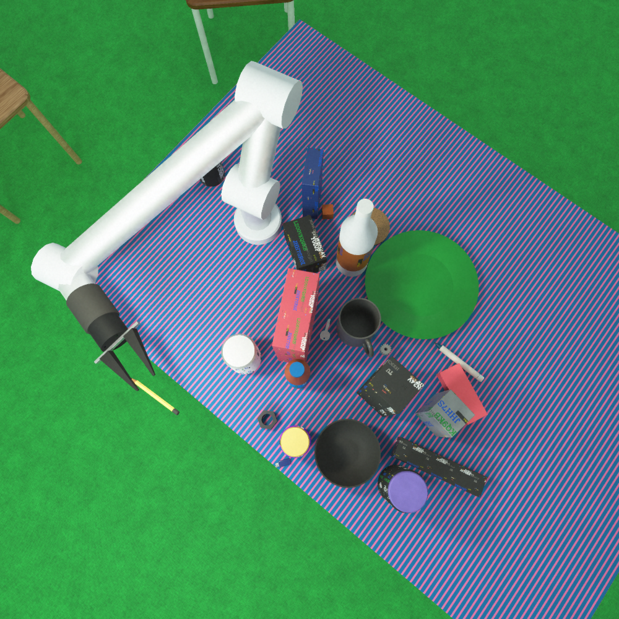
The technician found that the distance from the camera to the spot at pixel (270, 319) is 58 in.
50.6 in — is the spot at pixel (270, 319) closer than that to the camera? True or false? False
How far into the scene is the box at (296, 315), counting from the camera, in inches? 47.2 in
